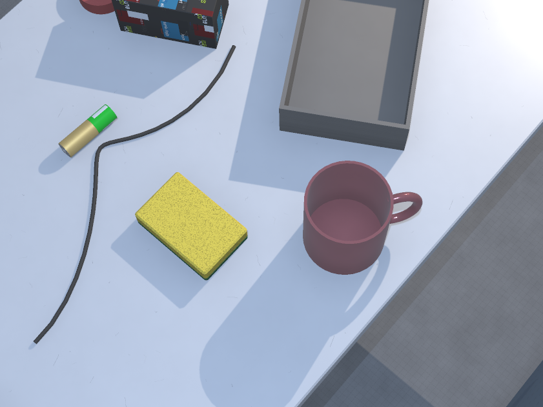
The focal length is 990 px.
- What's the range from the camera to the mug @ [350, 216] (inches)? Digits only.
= 42.8
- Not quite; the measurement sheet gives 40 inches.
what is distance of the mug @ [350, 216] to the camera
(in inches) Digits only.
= 40
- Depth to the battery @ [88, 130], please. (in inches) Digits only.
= 41
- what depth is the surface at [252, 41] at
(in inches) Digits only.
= 43.3
